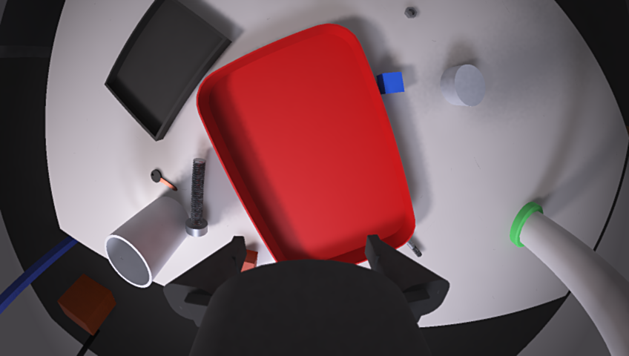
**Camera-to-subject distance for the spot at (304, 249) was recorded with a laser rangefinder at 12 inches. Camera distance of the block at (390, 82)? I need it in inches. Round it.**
9 inches

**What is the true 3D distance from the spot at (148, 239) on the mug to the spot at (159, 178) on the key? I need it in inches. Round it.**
4 inches

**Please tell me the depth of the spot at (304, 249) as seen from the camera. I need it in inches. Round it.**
12 inches

